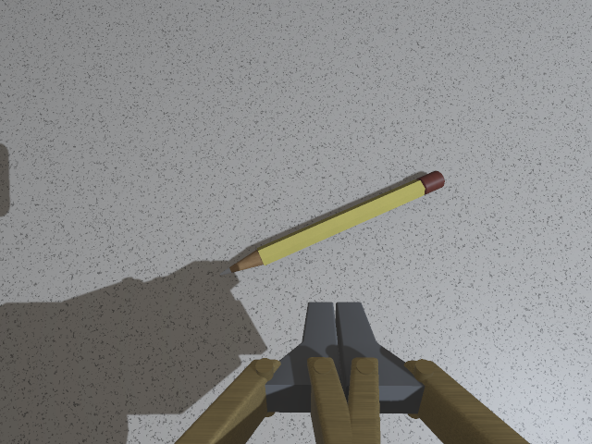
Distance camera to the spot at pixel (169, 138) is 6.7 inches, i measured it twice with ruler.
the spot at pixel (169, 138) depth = 6.7 inches
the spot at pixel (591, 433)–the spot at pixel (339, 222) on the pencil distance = 5.2 inches
